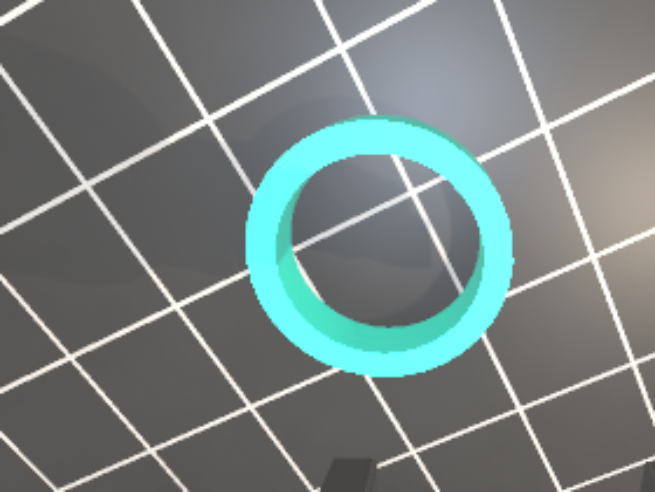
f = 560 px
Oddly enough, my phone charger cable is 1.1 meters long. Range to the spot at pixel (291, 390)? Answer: Around 0.257 meters
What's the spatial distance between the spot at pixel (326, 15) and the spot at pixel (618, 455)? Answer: Around 0.226 meters
